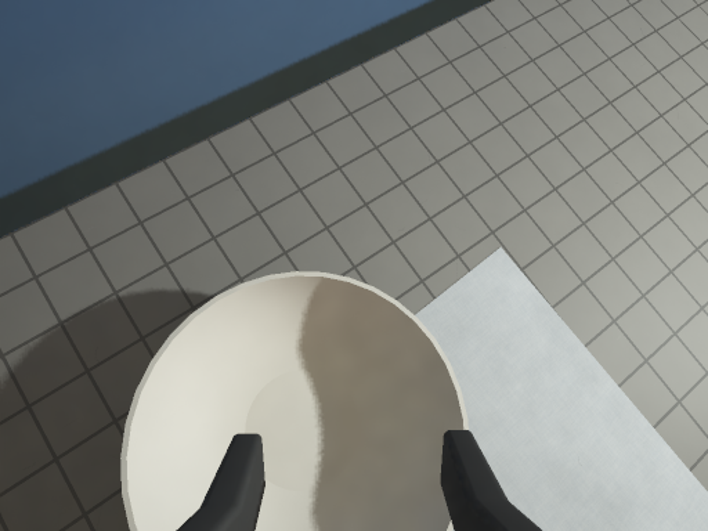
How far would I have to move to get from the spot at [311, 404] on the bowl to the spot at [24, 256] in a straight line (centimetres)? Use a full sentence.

The direct distance between the spot at [311, 404] on the bowl and the spot at [24, 256] works out to 23 cm.

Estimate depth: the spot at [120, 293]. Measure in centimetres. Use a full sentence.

Relative to the camera, the spot at [120, 293] sits at a depth of 29.8 cm.

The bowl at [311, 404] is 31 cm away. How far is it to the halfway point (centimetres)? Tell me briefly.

It works out to 15.5 cm.

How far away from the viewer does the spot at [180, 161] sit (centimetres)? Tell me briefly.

The depth at the spot at [180, 161] is 35.5 cm.

